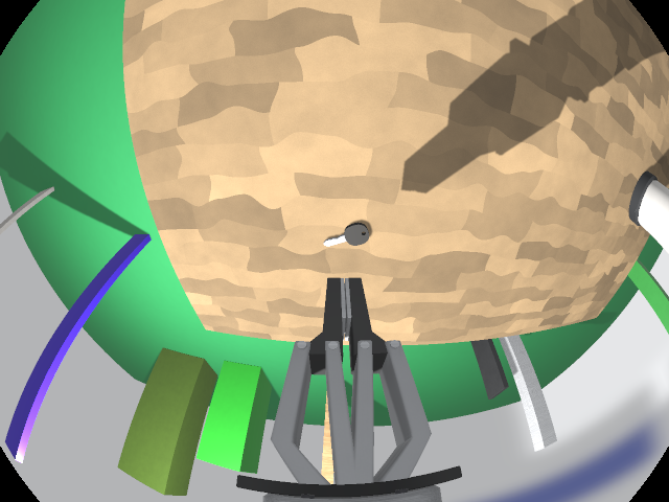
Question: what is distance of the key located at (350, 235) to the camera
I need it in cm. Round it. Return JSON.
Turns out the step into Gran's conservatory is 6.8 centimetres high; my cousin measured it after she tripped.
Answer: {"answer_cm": 21}

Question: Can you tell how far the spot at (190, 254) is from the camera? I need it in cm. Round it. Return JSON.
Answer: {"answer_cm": 24}

